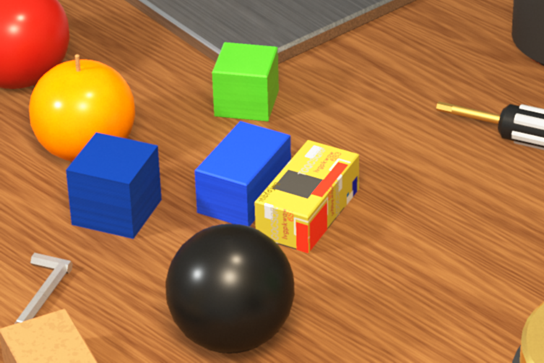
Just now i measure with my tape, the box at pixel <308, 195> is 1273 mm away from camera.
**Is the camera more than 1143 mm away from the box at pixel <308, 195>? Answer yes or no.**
Yes

